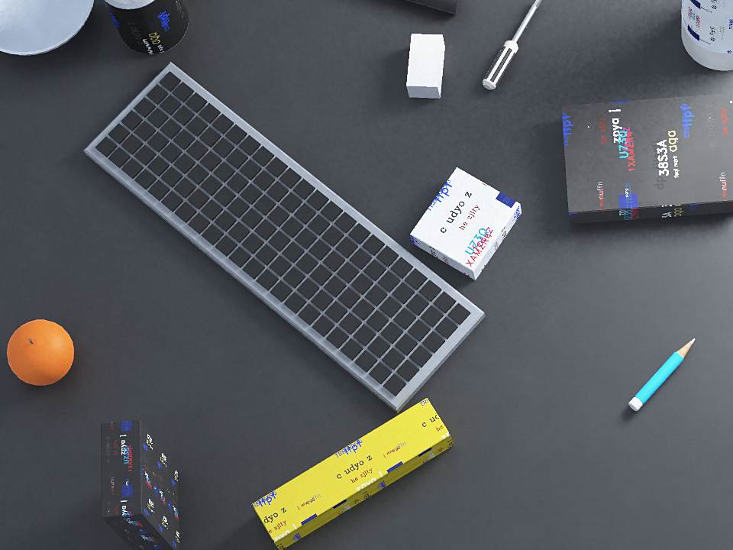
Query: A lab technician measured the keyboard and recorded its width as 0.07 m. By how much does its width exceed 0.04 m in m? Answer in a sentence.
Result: Going by the figure you gave, it's 0.03 m.
